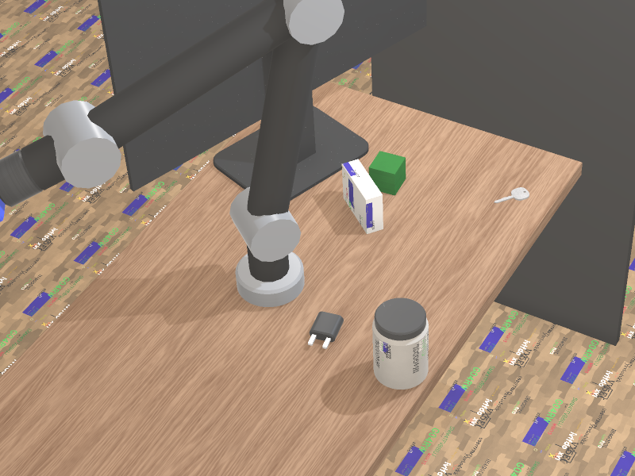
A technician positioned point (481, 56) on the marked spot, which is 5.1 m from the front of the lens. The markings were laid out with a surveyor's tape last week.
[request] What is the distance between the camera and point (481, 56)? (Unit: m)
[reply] The depth is 5.1 m.
